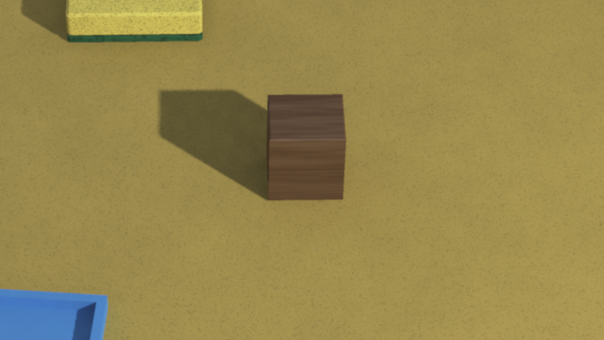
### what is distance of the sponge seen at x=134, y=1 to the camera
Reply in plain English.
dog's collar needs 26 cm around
The sponge seen at x=134, y=1 is at a depth of 151 cm.

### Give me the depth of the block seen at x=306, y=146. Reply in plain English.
The distance from the camera to the block seen at x=306, y=146 is 138 cm.

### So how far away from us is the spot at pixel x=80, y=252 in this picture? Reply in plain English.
The spot at pixel x=80, y=252 has a depth from the camera of 137 cm.

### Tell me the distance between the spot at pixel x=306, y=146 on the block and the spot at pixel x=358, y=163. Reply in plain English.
The distance from the spot at pixel x=306, y=146 on the block to the spot at pixel x=358, y=163 is 7 cm.

